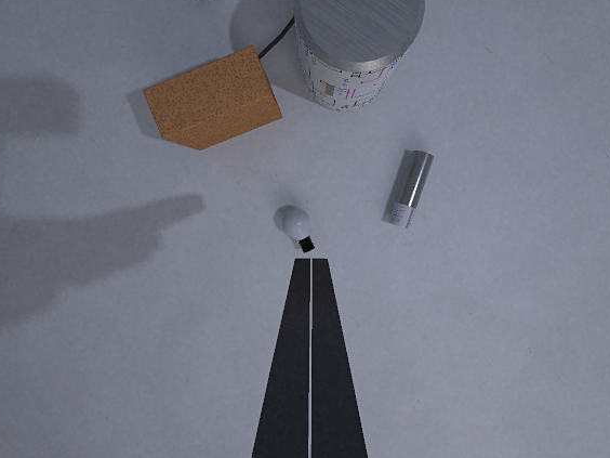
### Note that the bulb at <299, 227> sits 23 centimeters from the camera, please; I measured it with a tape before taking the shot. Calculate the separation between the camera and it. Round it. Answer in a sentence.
The depth is 23 centimeters.

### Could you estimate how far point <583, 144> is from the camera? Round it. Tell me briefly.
24 centimeters from the camera.

